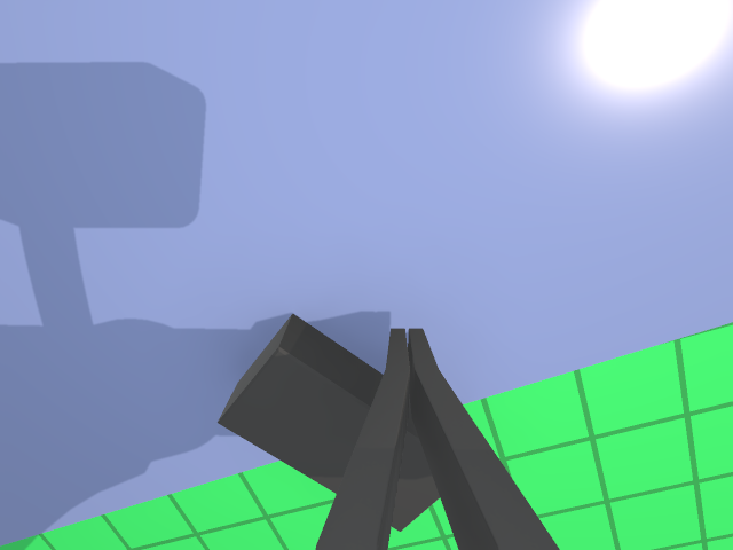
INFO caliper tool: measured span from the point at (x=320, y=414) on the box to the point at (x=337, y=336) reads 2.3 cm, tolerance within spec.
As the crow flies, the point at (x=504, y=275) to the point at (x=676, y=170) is 4.7 cm.
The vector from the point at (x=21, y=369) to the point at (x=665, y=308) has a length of 19 cm.
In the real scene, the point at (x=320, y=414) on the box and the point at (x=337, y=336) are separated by 2.3 cm, point to point.
